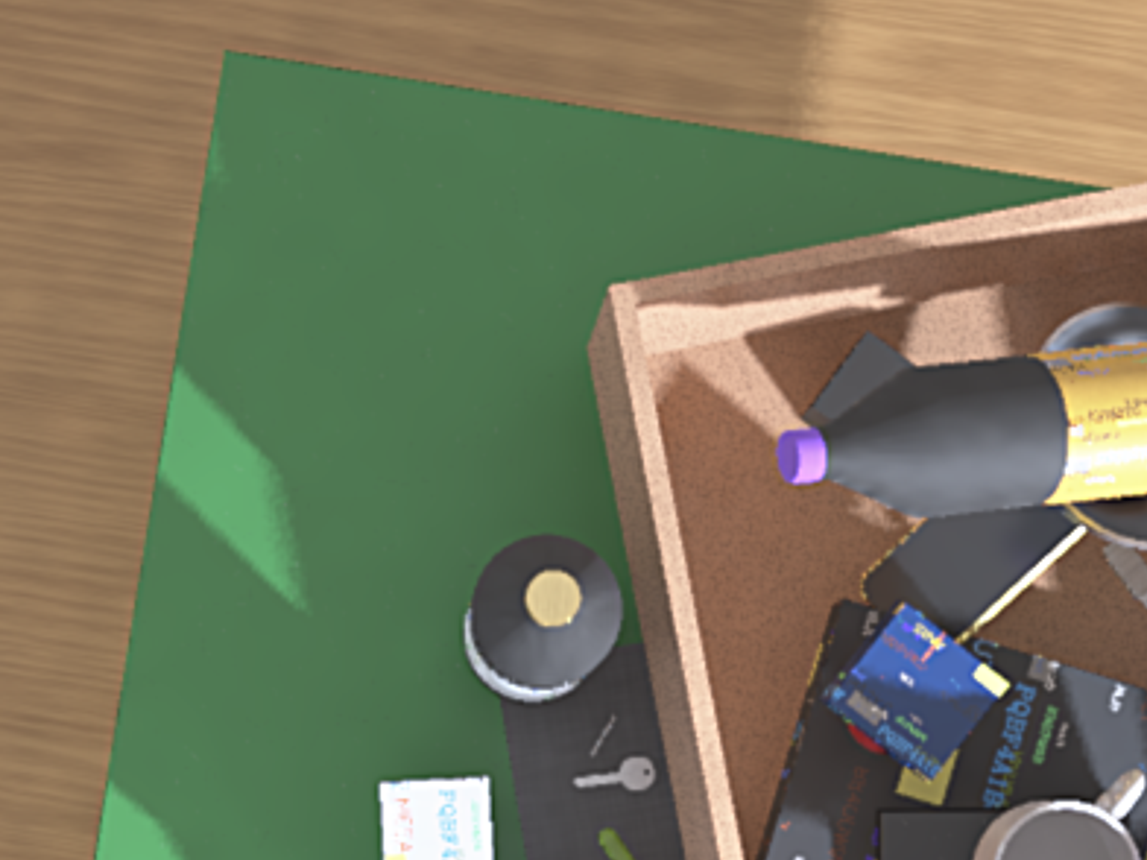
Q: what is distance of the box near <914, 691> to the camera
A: 1.88 metres.
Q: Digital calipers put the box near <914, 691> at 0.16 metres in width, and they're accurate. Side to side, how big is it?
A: 0.16 metres.
